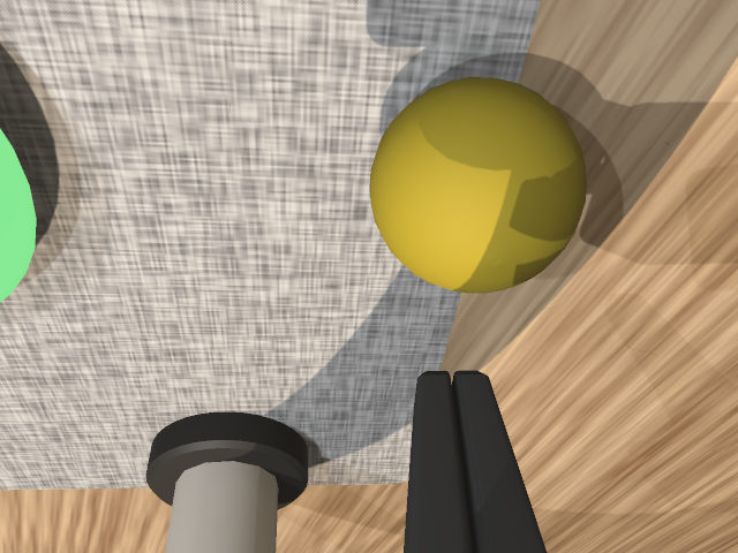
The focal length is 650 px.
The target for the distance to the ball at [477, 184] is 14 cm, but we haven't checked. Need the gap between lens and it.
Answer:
Approximately 17.2 cm.
